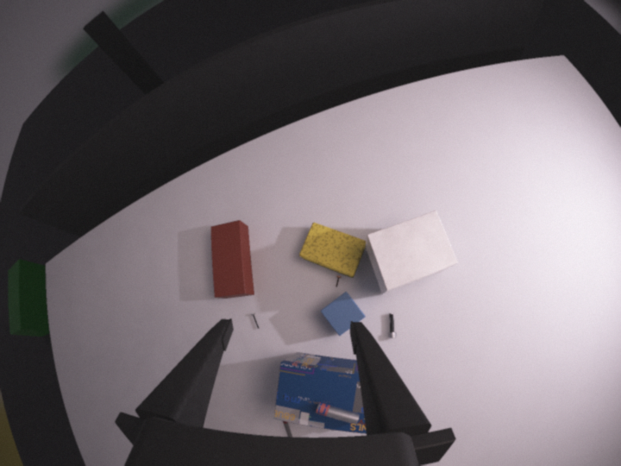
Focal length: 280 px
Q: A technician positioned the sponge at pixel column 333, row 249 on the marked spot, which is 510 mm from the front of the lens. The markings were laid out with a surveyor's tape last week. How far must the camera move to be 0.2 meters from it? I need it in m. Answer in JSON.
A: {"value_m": 0.31}
